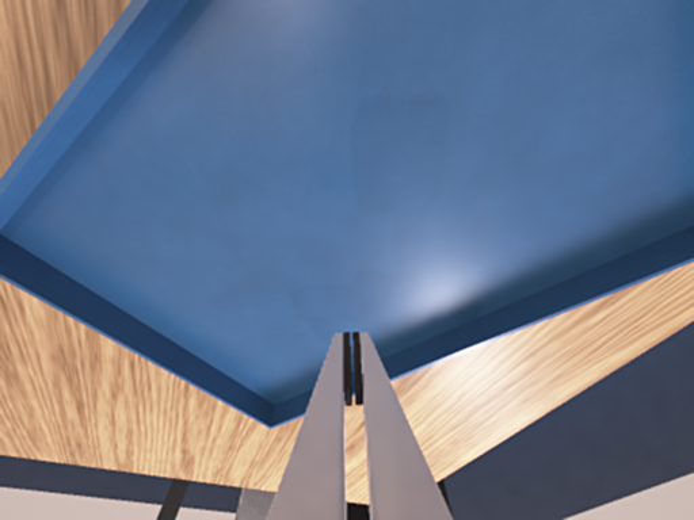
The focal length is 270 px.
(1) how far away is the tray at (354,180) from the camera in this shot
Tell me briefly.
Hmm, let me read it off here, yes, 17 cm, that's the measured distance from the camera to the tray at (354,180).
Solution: 17 cm, as you mentioned.
